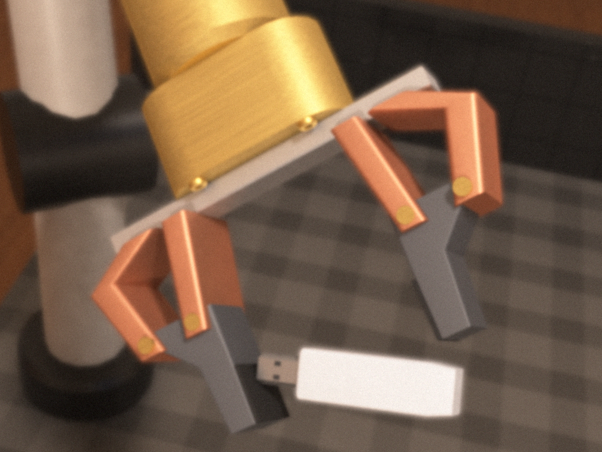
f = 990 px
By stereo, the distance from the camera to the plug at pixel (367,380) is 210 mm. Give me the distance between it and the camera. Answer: 210 mm
